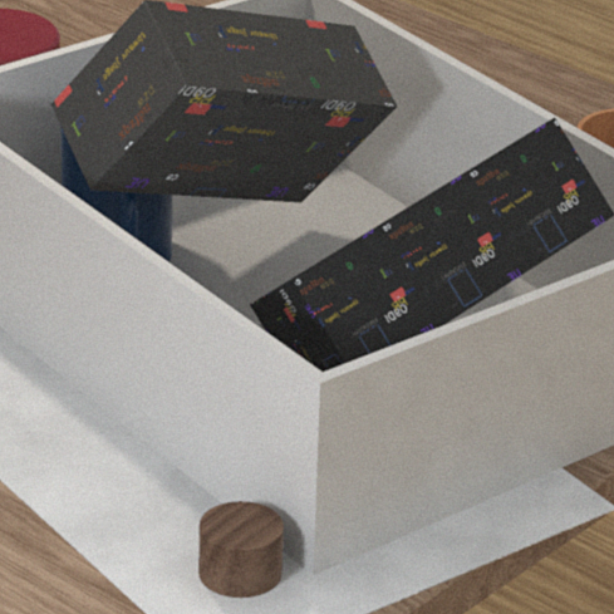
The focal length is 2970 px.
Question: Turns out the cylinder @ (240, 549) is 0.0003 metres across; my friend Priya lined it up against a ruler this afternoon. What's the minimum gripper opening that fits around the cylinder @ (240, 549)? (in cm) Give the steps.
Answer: 0.0003 metres can't be right, so I'll go by the picture.
Distance from the camera ≈ 154.9 cm
Edge pixels: (199, 549), (281, 549)
Size in the image = 281 - 199 = 82 px
True size = distance from the camera * size in the image / focal length = 154.9 * 82 / 2970 = 4.3 cm
